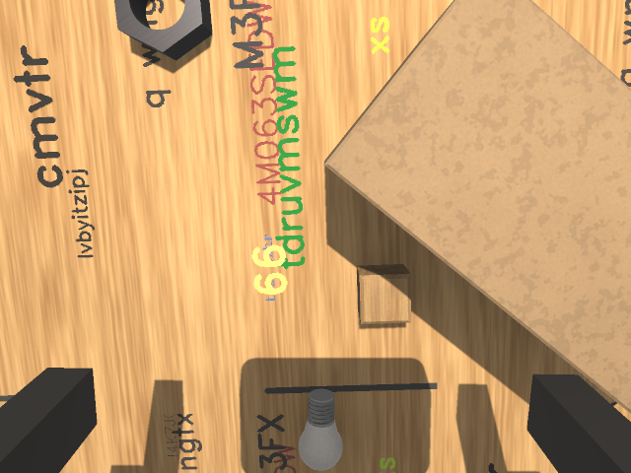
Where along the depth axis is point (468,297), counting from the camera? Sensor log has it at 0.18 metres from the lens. Depth: 0.18 metres.
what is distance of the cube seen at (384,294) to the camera The depth is 0.16 metres.
